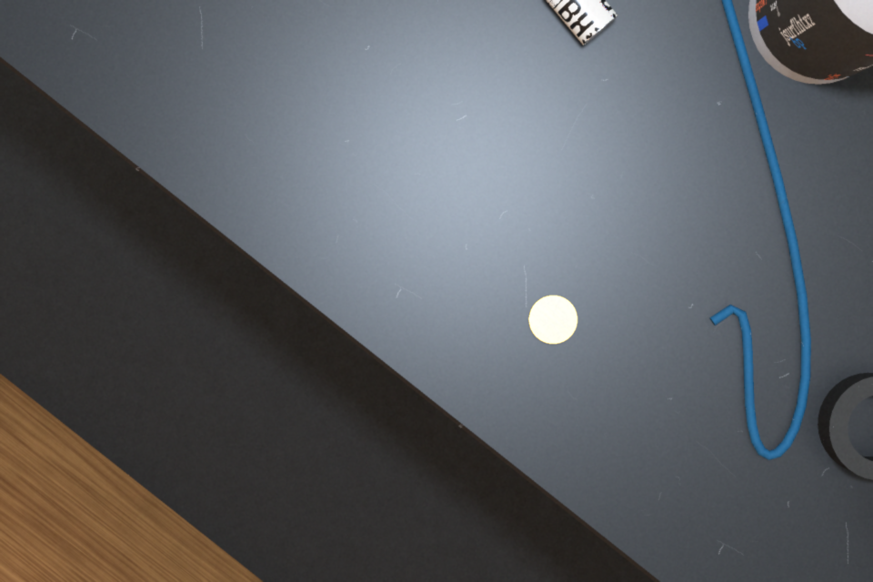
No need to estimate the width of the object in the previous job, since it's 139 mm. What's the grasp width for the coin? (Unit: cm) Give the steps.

Depth ≈ 64.0 cm
Edge pixels: (528, 319), (576, 319)
Size in pixels = 576 - 528 = 48 px
Focal length ≈ 1340 px
Actual size = depth × size in pixels / focal length = 64.0 × 48 / 1340 = 2.3 cm
